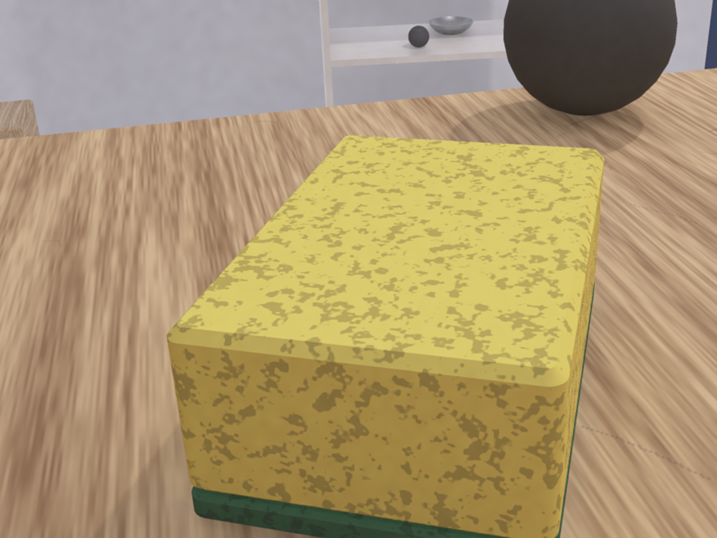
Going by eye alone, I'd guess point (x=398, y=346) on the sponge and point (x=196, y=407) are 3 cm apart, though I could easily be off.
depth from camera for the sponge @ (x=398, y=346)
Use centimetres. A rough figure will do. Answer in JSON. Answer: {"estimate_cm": 15}
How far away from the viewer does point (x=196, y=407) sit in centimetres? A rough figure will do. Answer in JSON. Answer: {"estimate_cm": 16}
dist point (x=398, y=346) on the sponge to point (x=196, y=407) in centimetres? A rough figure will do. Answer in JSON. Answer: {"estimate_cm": 4}
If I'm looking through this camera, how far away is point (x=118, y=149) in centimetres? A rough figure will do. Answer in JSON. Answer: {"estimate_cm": 37}
